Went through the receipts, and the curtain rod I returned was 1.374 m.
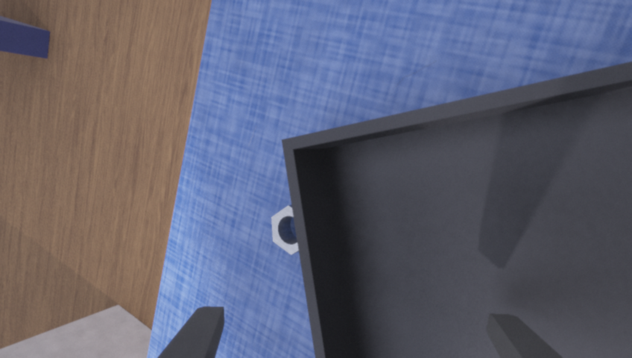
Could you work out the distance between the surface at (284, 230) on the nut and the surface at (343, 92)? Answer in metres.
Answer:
0.056 m.
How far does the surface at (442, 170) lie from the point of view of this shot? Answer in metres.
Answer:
0.126 m.
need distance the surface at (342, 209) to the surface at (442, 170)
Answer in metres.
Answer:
0.038 m.
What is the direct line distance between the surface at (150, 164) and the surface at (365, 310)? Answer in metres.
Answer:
1.613 m.
